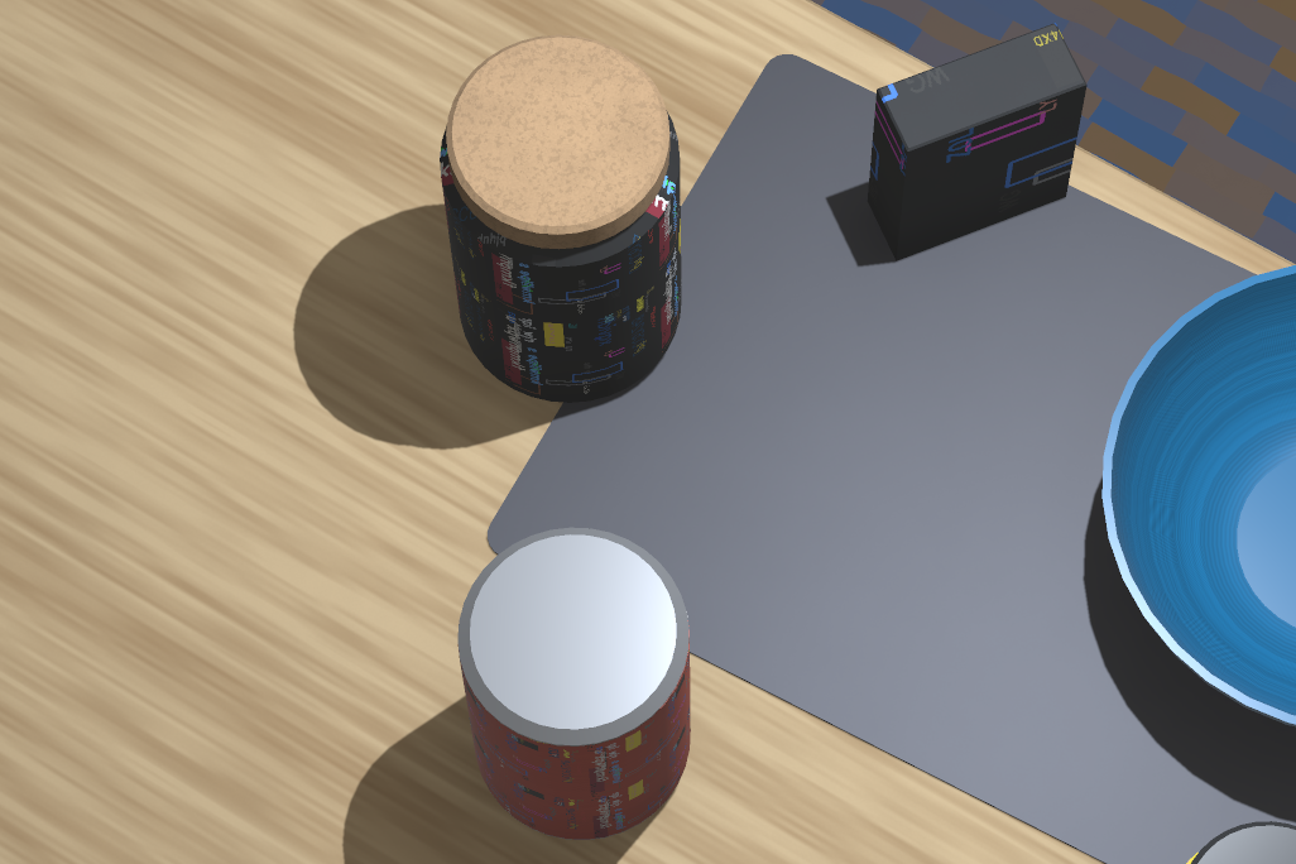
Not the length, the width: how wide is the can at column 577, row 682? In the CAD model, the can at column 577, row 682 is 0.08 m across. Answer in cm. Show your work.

True span = 8.0 cm, as given
No estimate is needed, so the answer is 8.0 cm.
